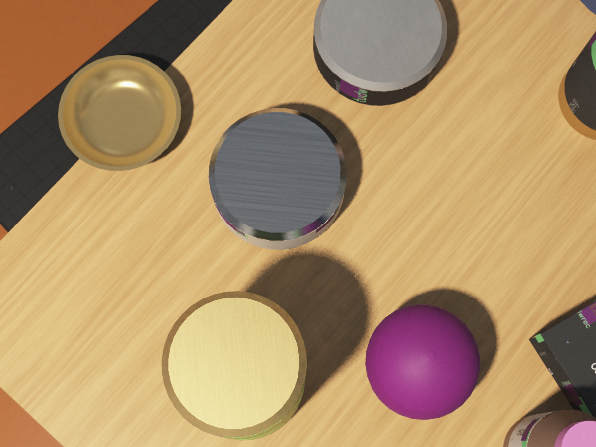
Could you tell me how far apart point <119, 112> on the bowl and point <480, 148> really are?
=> 236 millimetres
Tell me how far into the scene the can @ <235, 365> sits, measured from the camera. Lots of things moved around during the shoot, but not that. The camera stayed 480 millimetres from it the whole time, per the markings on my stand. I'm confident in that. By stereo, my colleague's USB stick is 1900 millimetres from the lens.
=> 480 millimetres
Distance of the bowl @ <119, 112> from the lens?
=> 622 millimetres
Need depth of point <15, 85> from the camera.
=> 1380 millimetres
